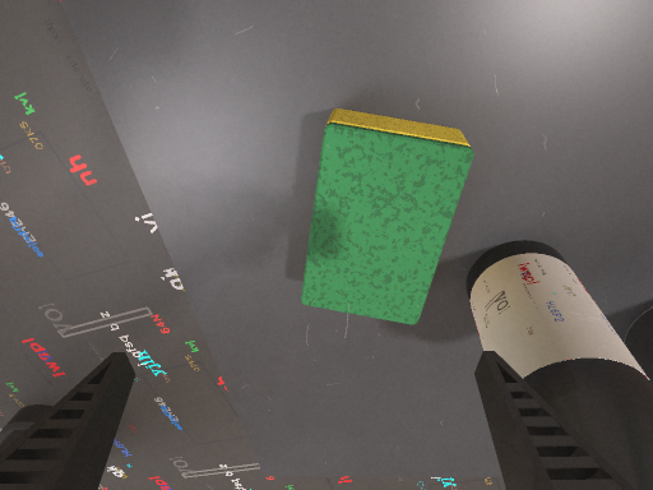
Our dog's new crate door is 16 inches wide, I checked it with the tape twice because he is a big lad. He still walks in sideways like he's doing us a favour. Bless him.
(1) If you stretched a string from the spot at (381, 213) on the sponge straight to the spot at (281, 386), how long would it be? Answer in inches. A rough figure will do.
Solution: 7 inches.
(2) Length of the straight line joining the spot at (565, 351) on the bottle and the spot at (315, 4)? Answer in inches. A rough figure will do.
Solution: 7 inches.
